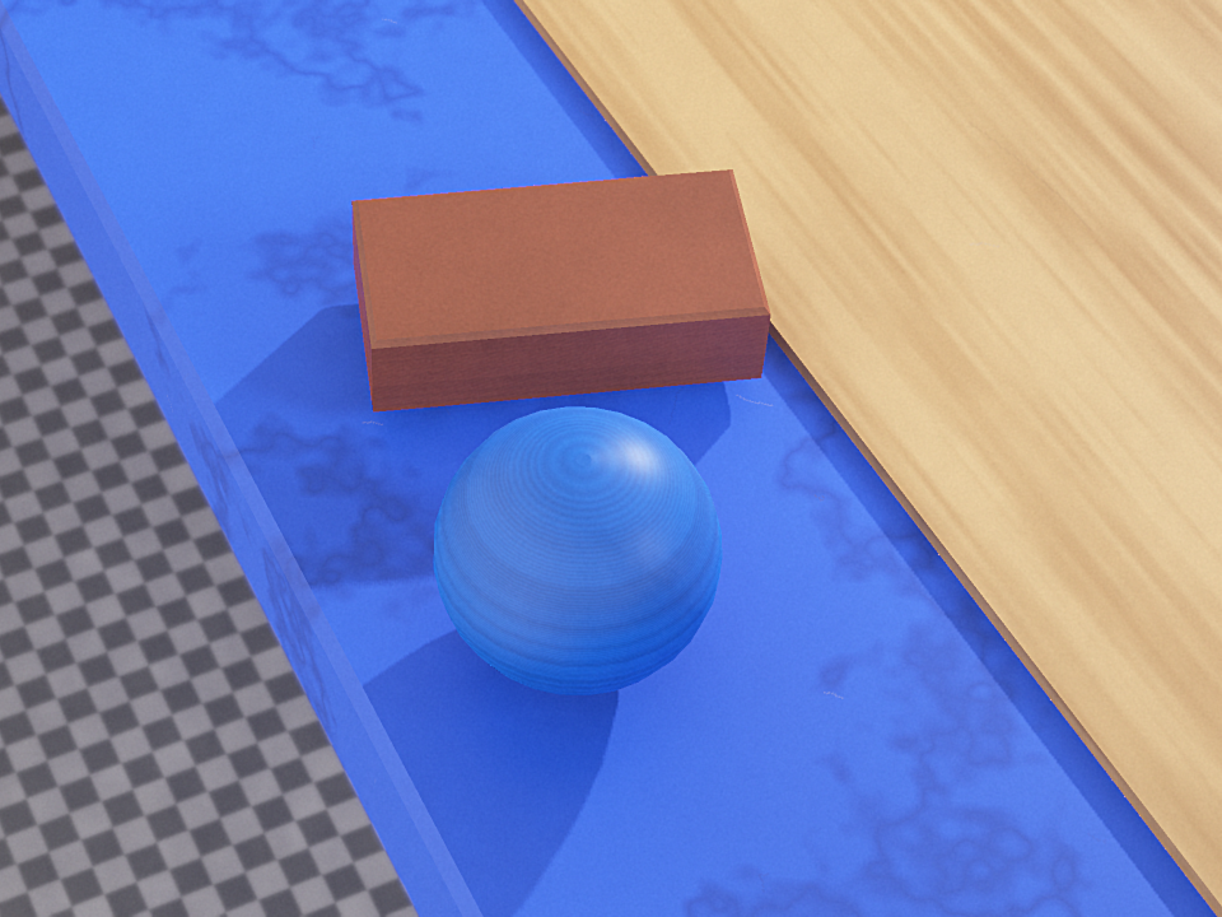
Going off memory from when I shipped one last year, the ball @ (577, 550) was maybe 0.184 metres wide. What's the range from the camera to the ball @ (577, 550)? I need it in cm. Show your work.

Actual size ≈ 3.9 cm
Edges: (434, 550), (721, 550)
Apparent size = 721 - 434 = 287 px
Focal length ≈ 2670 px
Depth = focal length · actual size / apparent size = 2670 · 3.9 / 287 = 36.3 cm
